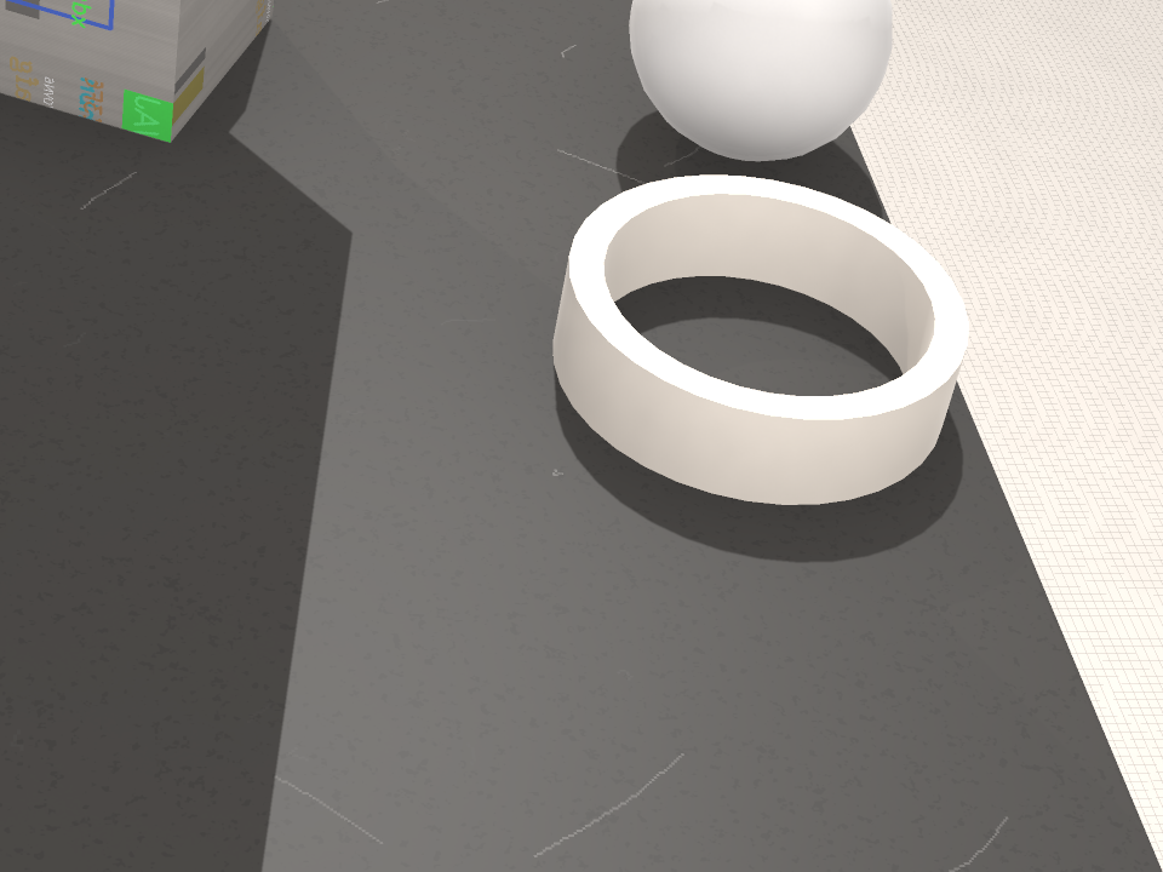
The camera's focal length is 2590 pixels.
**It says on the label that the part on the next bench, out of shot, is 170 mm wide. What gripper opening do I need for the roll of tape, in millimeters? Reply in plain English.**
Around 89 mm across.

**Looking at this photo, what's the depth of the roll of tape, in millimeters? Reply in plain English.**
It's roughly 548 mm from the lens.

